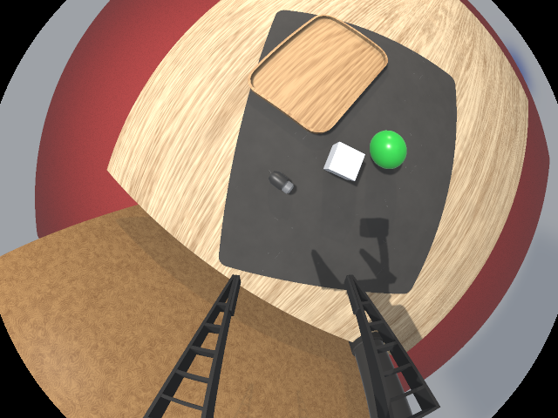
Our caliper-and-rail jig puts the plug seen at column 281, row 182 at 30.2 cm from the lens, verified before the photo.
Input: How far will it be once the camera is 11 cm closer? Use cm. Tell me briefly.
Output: That would be 19.2 cm.
